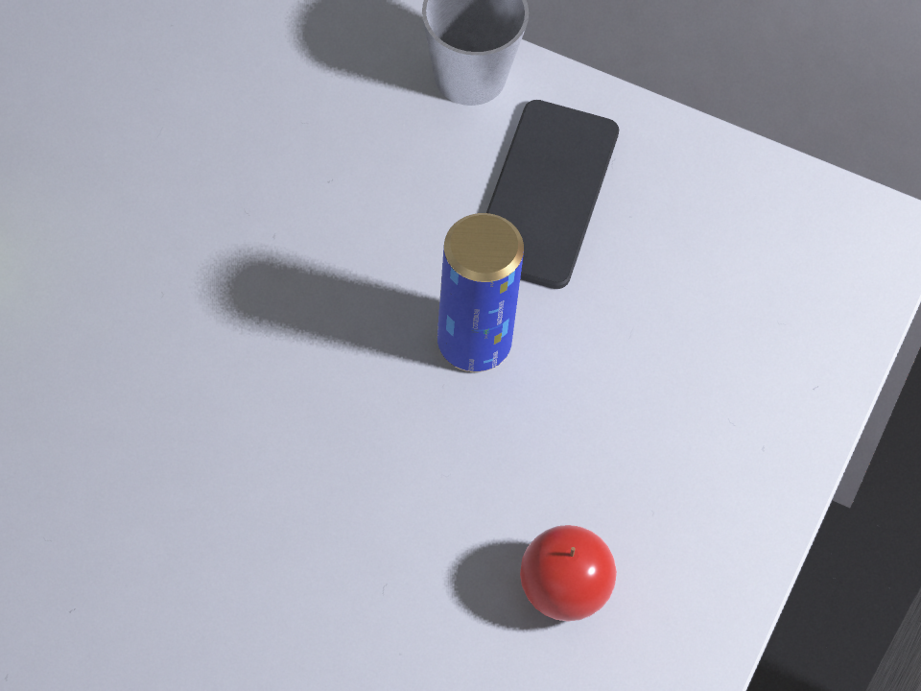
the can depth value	1.61 m.
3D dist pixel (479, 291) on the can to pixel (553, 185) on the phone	0.2 m.
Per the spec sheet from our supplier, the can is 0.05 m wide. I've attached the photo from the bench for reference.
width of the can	0.05 m.
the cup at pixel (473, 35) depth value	1.76 m.
